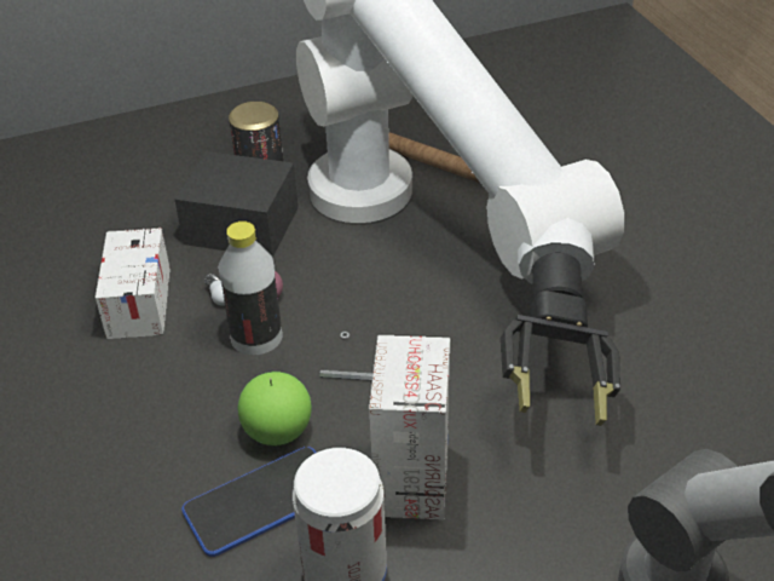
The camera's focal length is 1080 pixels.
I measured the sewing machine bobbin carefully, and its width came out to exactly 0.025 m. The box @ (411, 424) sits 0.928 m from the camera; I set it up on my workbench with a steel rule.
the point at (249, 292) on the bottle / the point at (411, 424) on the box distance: 0.279 m
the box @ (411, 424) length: 0.175 m
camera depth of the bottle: 1.124 m
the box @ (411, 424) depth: 0.928 m
